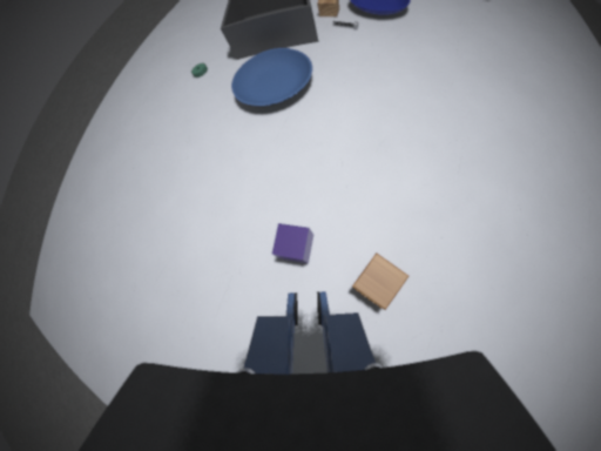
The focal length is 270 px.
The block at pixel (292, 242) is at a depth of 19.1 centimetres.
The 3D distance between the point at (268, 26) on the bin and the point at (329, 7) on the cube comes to 9.7 centimetres.
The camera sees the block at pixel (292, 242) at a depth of 19.1 centimetres.
